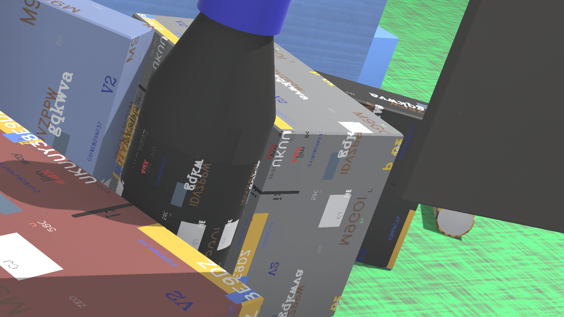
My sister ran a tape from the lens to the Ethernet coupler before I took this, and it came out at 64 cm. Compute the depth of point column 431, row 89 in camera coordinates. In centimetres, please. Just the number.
87.4
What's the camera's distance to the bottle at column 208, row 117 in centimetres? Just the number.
38.6
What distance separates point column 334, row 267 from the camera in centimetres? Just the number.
48.6
